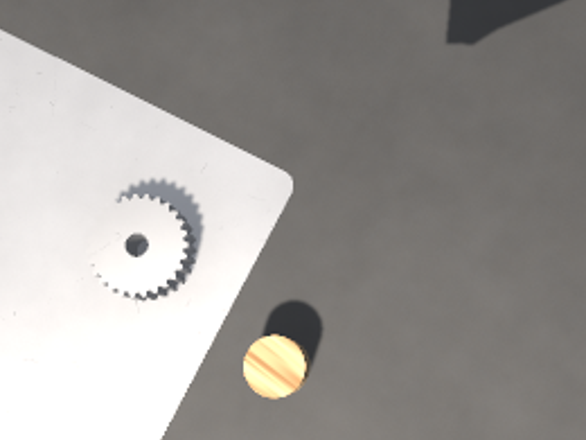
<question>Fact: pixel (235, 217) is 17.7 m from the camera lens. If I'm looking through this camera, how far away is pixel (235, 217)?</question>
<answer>It looks closer to 17.7 inches, so I'd double-check that 17.7 m.</answer>
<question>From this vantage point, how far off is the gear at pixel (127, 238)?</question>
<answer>16.9 inches.</answer>
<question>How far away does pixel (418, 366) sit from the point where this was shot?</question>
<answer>16.7 inches.</answer>
